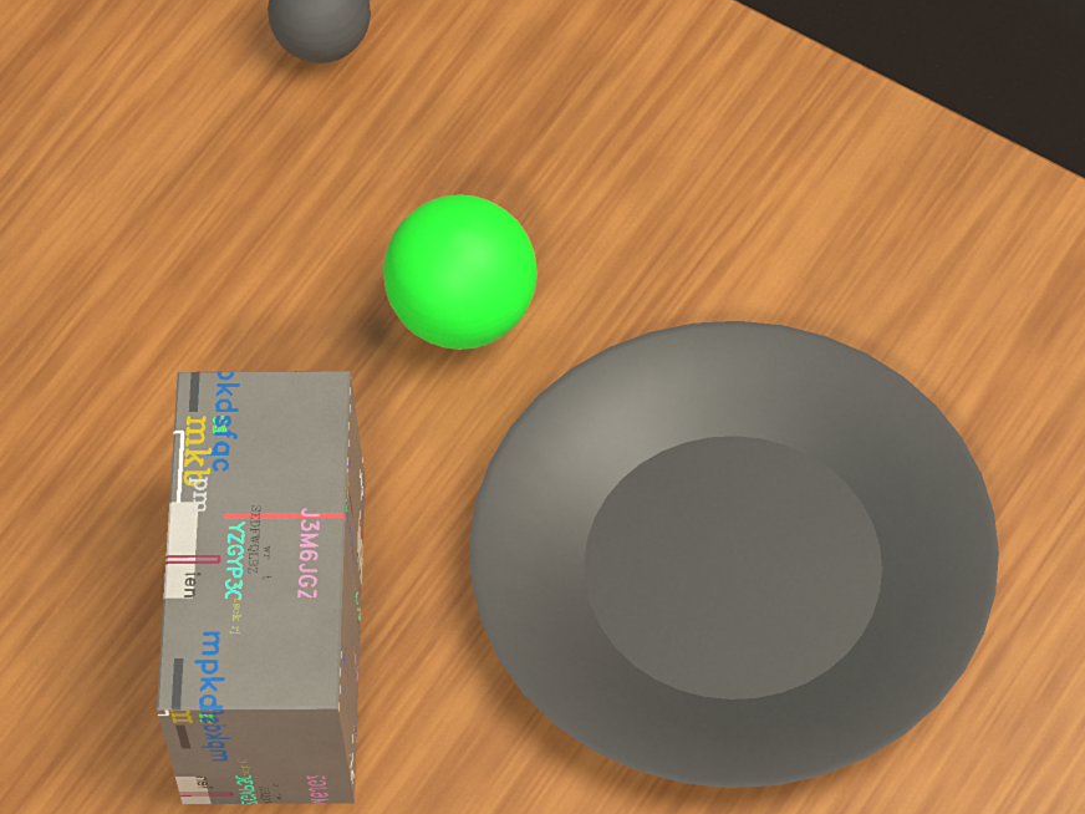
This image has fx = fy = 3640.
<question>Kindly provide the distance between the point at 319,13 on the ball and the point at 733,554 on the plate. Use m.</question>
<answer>0.3</answer>
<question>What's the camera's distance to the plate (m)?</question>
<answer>1.3</answer>
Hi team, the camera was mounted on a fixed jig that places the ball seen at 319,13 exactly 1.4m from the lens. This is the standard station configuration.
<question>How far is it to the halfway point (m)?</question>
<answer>0.7</answer>
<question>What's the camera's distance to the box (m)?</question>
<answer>1.2</answer>
